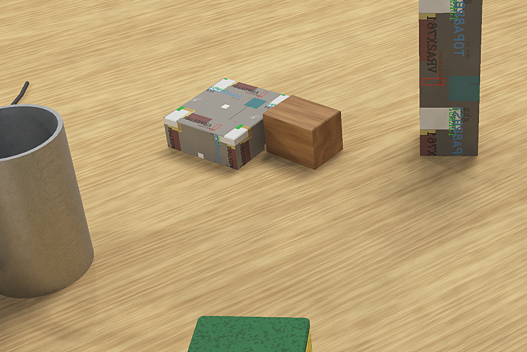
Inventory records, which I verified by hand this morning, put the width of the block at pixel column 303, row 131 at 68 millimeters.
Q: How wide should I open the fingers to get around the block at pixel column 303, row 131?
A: 68 millimeters.
